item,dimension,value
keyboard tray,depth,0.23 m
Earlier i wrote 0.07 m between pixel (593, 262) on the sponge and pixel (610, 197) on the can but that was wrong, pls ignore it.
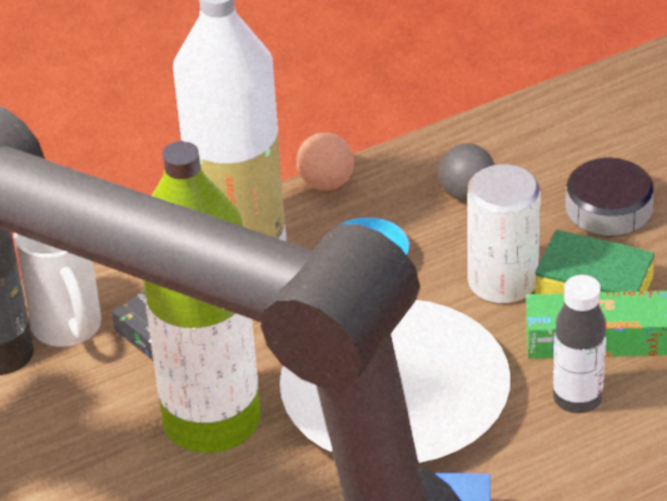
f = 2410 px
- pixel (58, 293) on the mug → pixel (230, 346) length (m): 0.22
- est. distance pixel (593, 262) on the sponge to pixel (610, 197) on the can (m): 0.09
